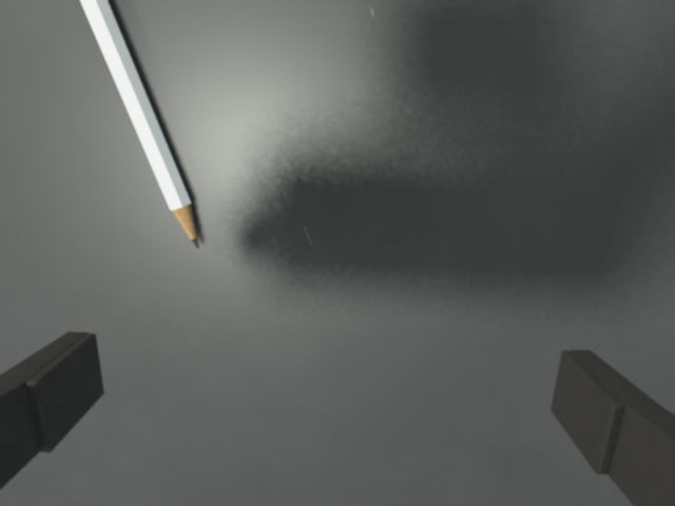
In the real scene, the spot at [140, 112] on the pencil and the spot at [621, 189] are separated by 18.1 cm, point to point.
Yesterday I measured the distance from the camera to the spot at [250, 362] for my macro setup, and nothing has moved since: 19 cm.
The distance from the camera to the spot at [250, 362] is 19 cm.
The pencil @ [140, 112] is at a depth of 15.1 cm.
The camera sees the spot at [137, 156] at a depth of 16.4 cm.
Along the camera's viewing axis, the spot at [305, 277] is 17.7 cm out.
